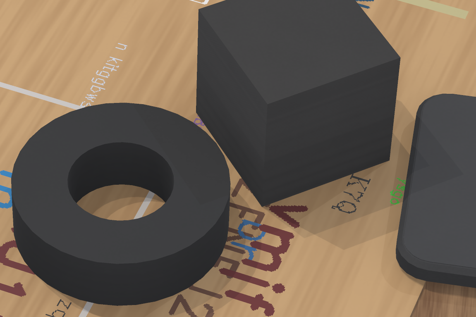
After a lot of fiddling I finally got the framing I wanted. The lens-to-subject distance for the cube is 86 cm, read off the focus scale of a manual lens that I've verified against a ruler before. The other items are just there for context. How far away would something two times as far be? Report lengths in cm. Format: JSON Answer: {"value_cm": 172}
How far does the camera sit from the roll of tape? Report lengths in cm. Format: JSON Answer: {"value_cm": 85.1}
